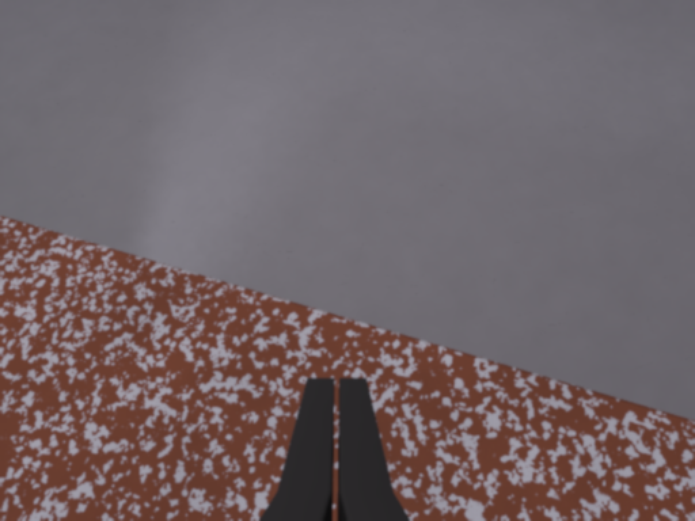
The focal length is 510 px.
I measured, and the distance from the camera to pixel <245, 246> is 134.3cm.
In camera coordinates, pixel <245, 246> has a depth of 134.3cm.
